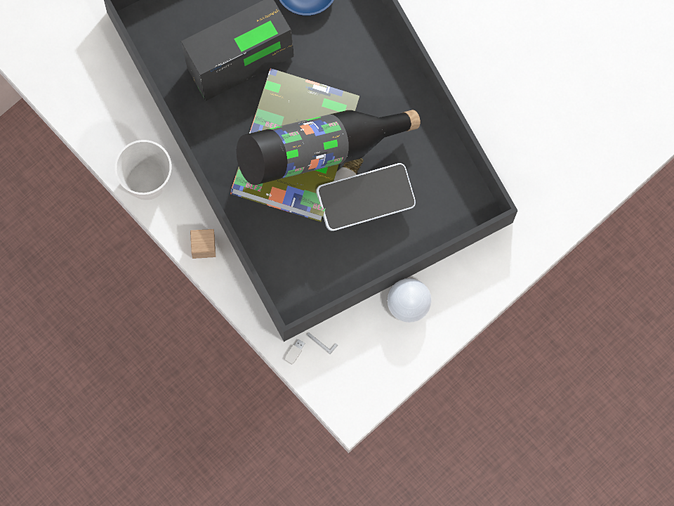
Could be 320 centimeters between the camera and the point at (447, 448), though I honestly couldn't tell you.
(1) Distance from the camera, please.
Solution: 414 centimeters.
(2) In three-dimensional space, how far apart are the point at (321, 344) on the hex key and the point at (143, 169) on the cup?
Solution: 39 centimeters.
